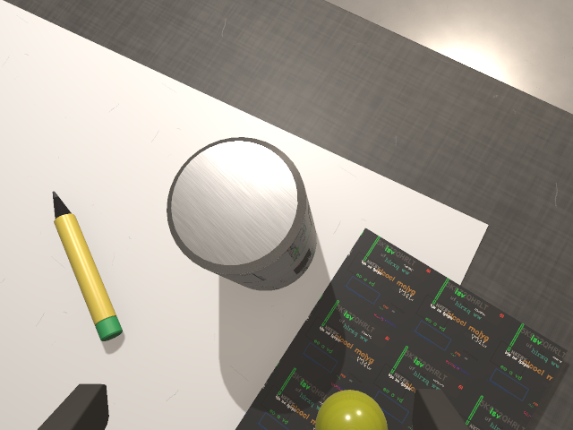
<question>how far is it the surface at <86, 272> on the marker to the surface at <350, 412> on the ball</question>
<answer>21 cm.</answer>
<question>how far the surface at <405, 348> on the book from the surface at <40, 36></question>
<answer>40.4 cm.</answer>
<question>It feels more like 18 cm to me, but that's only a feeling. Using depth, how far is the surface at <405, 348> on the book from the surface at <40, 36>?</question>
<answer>40.4 cm.</answer>
